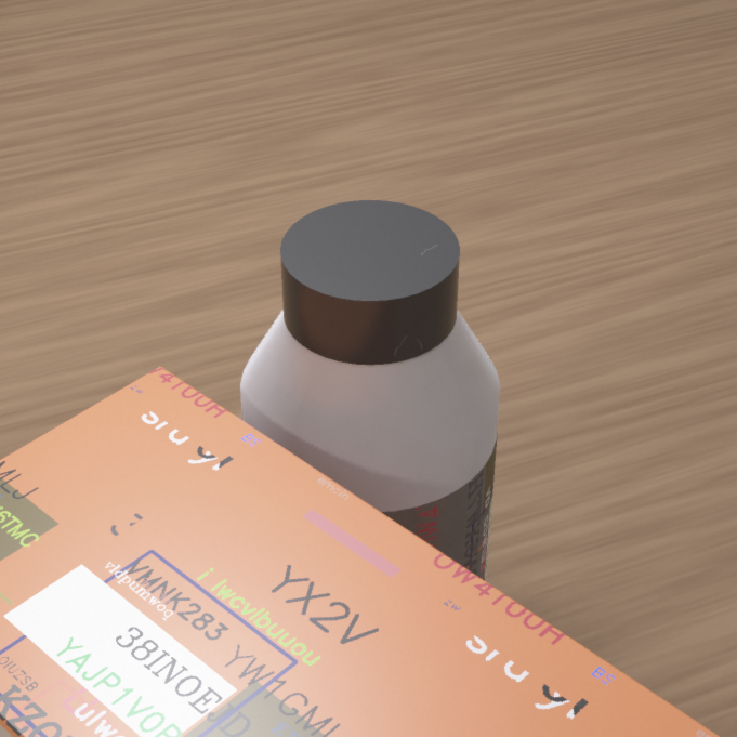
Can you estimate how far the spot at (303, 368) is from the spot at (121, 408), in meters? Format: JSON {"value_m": 0.032}
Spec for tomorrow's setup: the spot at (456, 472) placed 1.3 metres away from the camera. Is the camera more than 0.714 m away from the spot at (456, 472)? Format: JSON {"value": false}
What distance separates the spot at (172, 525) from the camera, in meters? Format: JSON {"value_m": 0.222}
